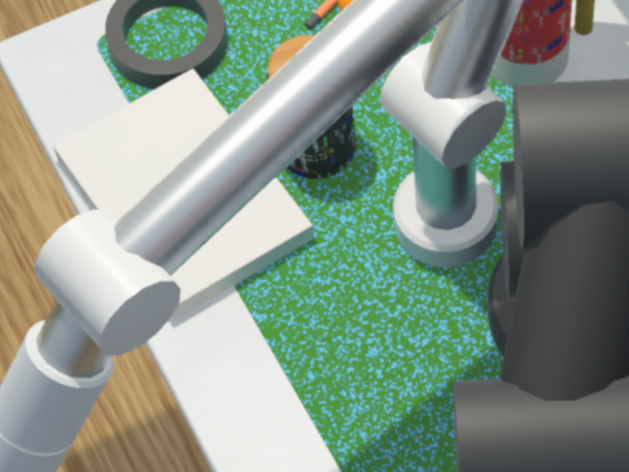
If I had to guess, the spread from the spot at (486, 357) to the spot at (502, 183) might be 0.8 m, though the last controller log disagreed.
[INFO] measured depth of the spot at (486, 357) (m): 1.7
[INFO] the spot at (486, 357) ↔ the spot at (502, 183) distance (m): 0.2
